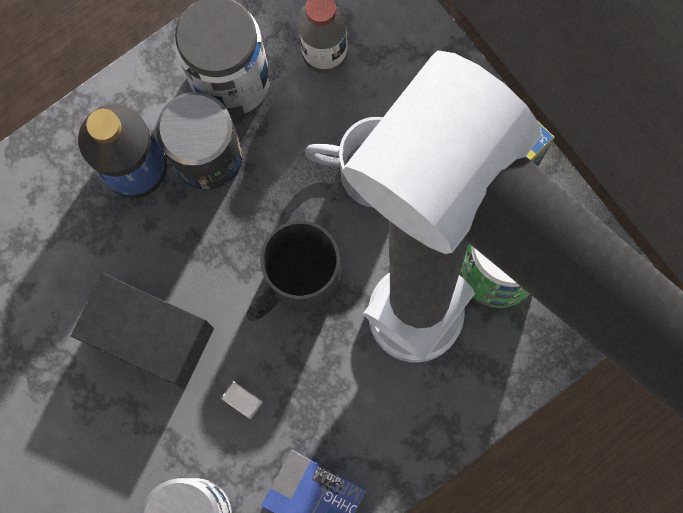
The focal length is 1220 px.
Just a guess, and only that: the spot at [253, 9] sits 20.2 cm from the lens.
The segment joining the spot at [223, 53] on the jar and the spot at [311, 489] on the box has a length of 43.3 cm.
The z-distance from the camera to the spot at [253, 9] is 133.1 cm.
